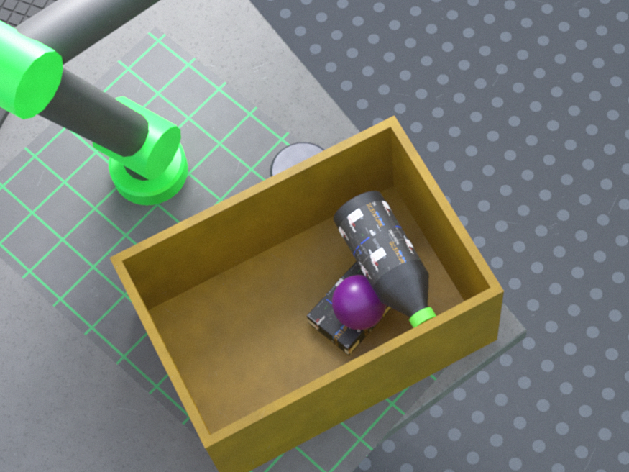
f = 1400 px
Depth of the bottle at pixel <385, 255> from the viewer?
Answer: Depth: 5.4 feet.
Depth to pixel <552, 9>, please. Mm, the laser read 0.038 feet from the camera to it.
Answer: That 0.038 feet doesn't fit this picture. I'd estimate 9.4 feet.
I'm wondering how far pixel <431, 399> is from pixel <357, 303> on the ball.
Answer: Straight line: 0.5 feet.
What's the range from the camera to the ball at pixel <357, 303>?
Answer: 5.5 feet, roughly.
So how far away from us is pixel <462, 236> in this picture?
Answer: It's roughly 5.3 feet from the lens.
